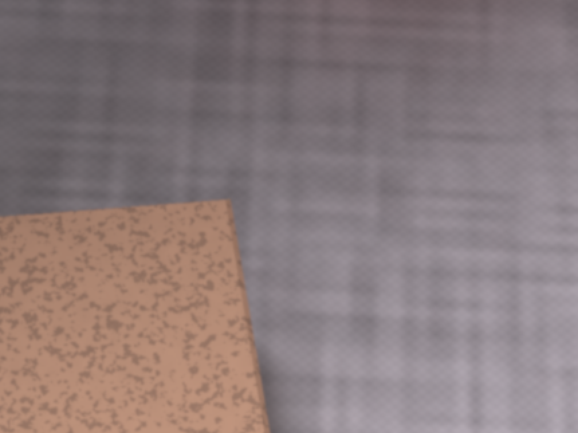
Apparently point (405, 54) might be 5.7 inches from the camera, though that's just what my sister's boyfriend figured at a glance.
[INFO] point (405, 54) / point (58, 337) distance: 3.5 inches
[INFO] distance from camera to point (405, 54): 19.2 inches
